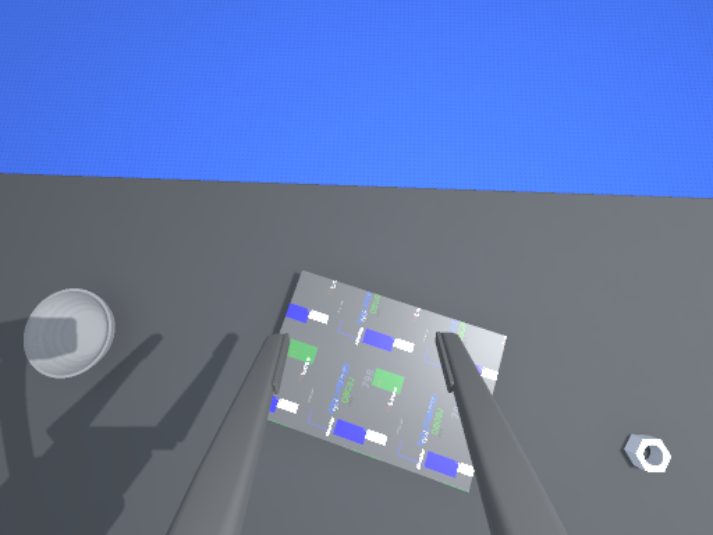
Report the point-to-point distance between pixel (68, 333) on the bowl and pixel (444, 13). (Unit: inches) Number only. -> 73.3
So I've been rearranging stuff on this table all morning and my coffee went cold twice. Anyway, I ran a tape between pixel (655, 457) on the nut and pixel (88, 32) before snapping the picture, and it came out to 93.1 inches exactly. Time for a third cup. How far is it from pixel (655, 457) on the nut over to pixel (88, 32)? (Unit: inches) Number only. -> 93.1
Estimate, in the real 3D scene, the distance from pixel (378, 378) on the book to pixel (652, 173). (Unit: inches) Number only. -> 65.2
